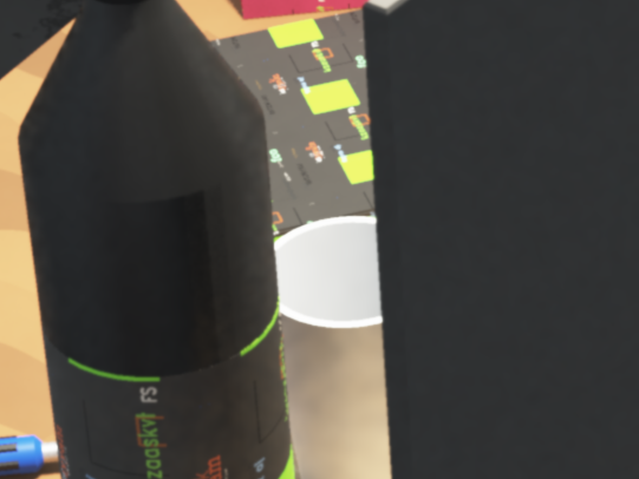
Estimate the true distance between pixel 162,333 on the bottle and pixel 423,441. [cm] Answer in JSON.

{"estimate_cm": 31.6}

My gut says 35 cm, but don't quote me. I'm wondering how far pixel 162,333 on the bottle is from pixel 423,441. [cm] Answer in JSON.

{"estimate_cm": 31.6}

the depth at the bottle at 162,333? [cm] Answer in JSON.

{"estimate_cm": 133.1}

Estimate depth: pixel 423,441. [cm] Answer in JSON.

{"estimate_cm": 102.7}

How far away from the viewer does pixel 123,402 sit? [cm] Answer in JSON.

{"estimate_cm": 135.2}

